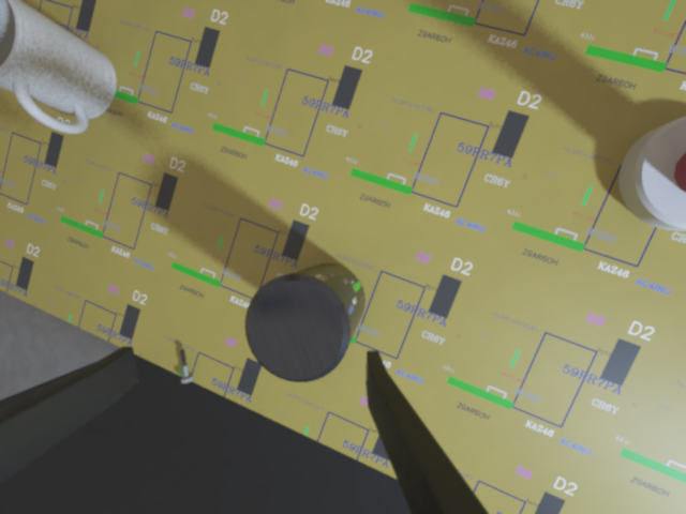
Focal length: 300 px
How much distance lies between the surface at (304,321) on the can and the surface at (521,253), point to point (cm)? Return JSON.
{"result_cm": 20.8}
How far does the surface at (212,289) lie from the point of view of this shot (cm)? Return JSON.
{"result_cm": 32.7}
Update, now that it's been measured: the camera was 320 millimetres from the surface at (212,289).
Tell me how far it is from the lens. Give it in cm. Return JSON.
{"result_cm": 32}
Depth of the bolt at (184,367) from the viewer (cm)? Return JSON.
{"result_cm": 32.2}
